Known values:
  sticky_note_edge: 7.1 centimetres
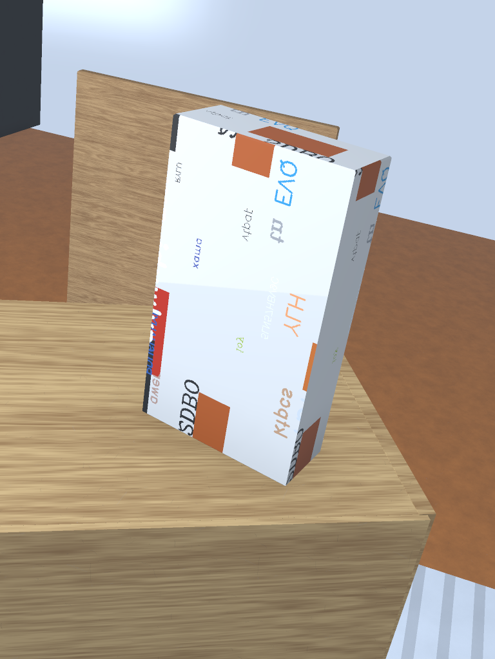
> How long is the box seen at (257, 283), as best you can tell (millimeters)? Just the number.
164
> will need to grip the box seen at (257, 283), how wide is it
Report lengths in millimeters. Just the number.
97
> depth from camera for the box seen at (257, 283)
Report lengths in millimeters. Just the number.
351
